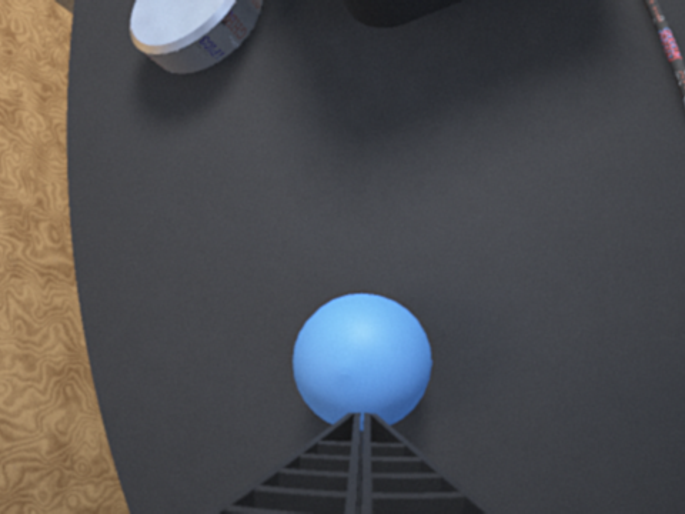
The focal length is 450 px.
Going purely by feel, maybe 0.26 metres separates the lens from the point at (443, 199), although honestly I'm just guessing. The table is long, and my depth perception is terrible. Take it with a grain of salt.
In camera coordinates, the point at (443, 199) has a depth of 0.21 metres.
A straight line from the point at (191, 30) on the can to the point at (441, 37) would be 0.14 metres long.
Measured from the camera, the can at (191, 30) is 0.22 metres away.
